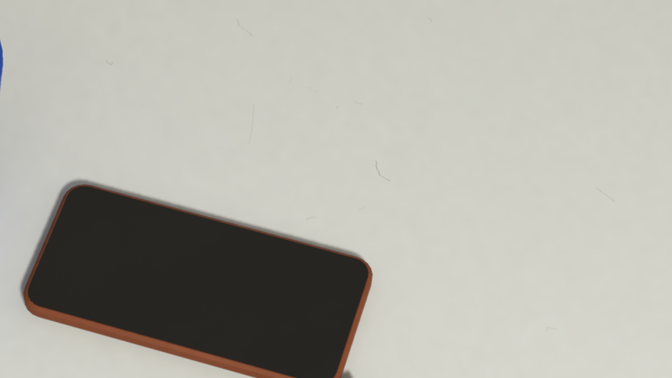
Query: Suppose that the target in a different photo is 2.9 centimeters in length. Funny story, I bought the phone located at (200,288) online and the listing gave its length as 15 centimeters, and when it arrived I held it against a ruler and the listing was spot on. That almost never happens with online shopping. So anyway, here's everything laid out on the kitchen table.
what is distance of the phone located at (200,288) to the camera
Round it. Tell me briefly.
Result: It's 99 centimeters away.
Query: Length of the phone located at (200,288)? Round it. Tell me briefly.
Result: I'll go with the given 15 centimeters.
